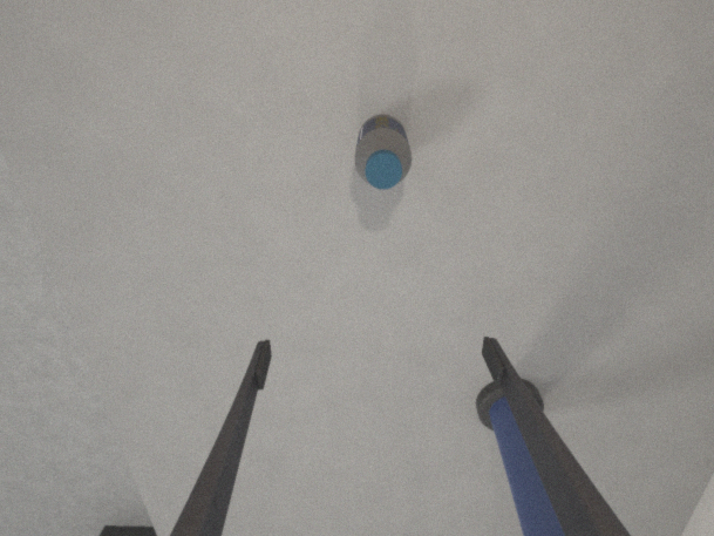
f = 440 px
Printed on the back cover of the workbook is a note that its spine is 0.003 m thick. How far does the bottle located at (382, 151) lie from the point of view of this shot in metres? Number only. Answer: 0.355
